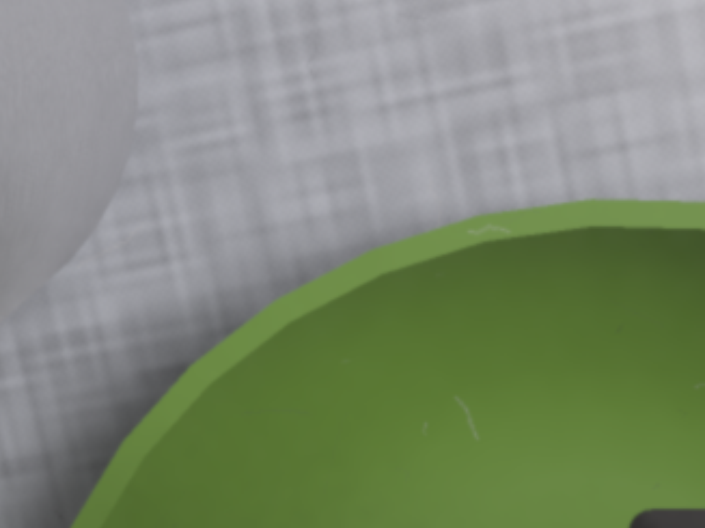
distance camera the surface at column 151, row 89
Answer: ~0.188m
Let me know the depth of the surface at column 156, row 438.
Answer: ~0.163m
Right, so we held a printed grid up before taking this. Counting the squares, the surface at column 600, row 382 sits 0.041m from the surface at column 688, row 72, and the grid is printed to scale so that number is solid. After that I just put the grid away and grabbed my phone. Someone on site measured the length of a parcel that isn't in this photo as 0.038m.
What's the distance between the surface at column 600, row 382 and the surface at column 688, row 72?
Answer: 0.041m
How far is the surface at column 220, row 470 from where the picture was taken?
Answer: ~0.177m
